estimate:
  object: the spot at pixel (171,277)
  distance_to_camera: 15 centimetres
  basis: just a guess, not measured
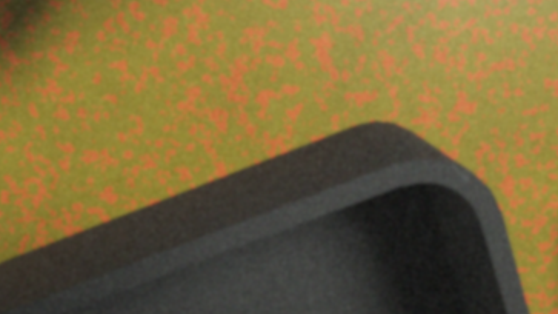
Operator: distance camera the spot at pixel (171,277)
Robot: ~14.4 centimetres.
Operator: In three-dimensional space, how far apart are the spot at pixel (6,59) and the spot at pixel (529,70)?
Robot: ~13.7 centimetres.
